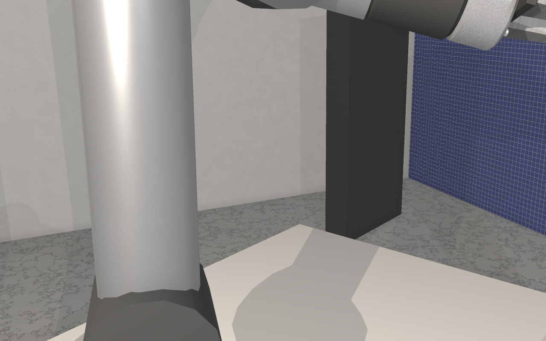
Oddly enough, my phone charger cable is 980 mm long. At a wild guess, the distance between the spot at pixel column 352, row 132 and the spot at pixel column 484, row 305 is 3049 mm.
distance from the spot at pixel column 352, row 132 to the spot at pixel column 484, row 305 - 2287 mm
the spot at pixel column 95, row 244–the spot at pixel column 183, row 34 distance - 133 mm
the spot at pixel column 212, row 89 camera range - 3568 mm
